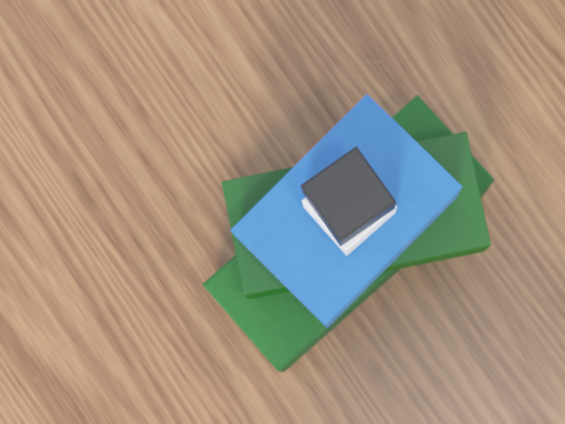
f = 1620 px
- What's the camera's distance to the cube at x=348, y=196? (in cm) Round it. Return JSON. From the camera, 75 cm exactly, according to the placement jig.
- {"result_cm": 75}
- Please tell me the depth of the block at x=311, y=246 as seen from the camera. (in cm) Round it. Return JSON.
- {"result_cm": 81}
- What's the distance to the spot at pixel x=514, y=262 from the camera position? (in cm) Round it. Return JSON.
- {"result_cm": 99}
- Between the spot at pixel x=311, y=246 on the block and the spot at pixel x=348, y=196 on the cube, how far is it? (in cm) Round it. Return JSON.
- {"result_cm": 7}
